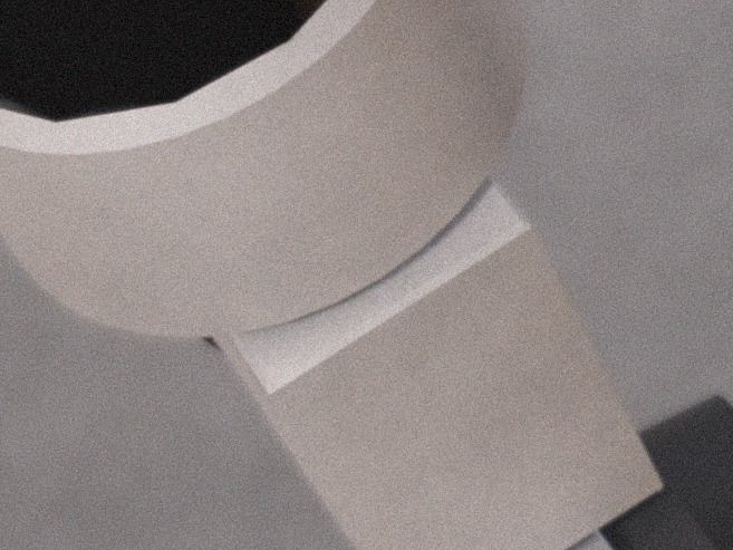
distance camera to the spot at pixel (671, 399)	342cm
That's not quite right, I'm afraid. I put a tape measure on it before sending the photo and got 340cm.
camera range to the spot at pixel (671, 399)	340cm
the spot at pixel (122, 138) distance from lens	55cm
